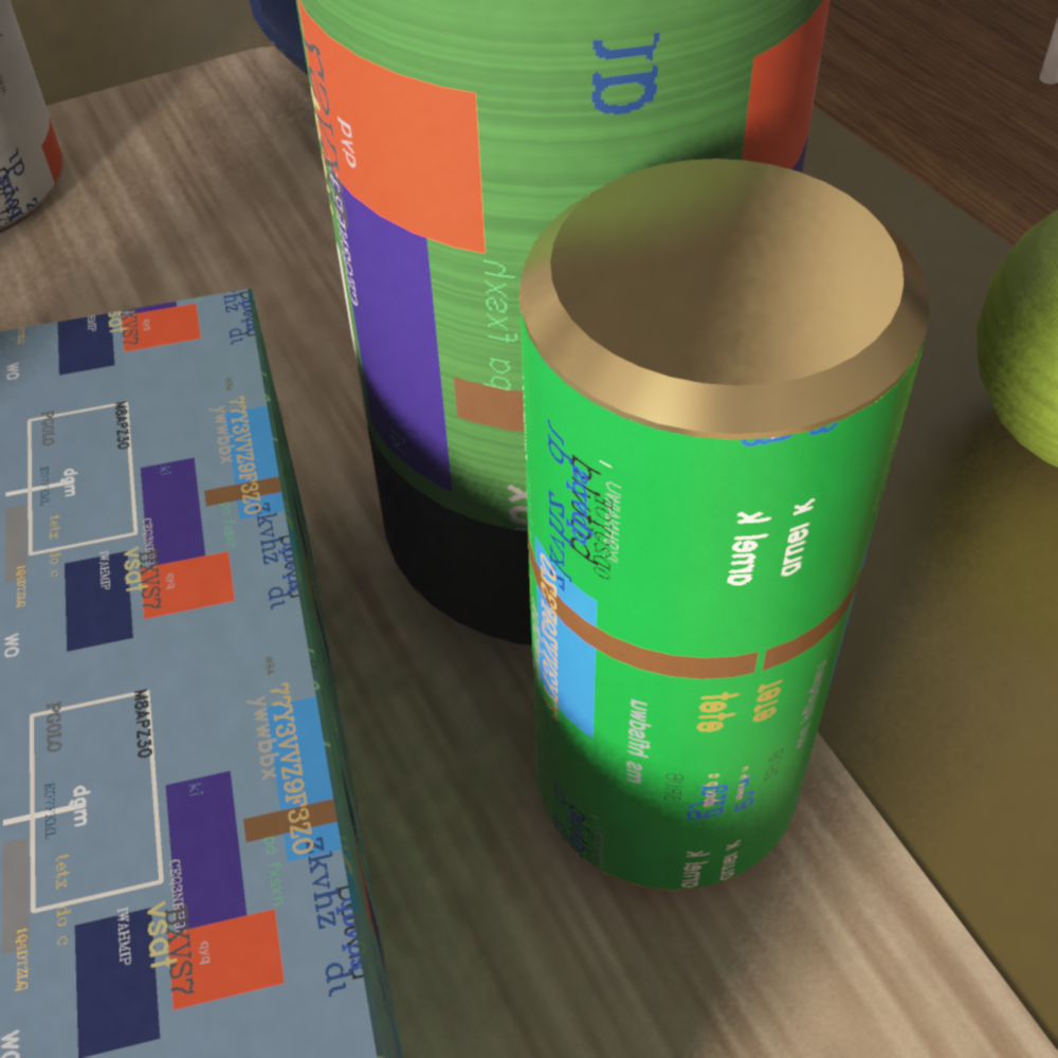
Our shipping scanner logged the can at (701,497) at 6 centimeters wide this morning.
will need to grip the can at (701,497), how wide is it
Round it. 6 centimeters wide.
